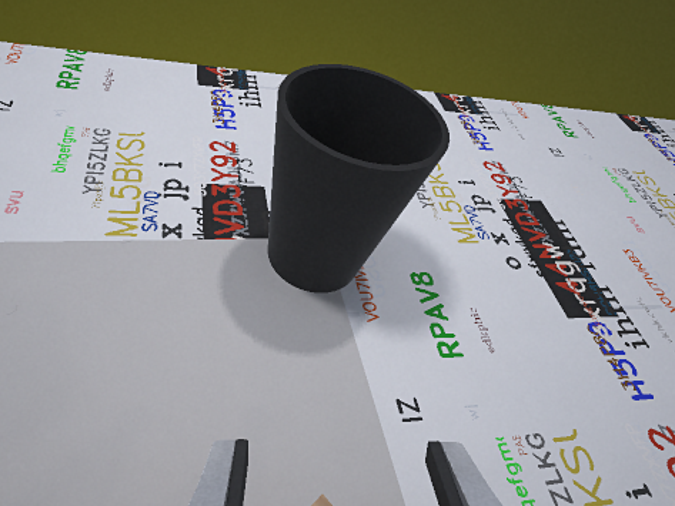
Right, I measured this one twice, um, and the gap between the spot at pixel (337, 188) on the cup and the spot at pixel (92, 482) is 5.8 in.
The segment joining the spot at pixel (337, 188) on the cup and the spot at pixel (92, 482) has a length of 5.8 in.
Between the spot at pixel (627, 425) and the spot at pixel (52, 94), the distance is 15.8 in.
